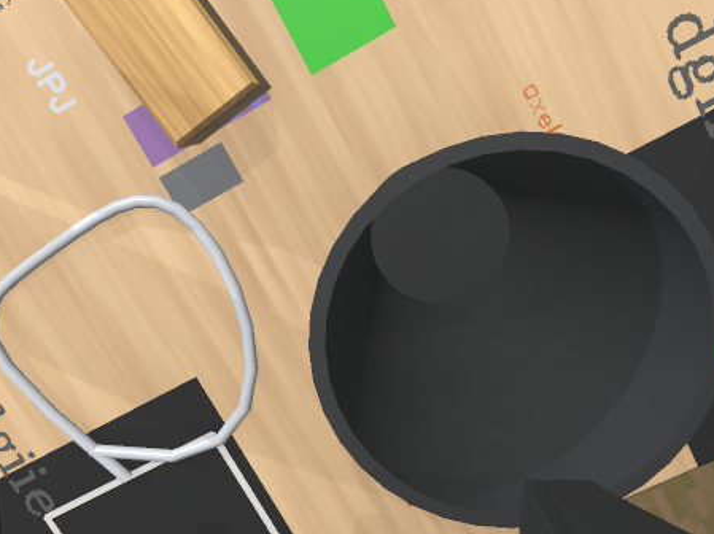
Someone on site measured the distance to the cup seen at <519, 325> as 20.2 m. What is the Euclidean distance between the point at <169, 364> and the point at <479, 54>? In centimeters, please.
approximately 14.9 cm
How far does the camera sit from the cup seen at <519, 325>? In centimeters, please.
Roughly 20.2 cm. The 20.2 m figure must have the wrong number or unit.
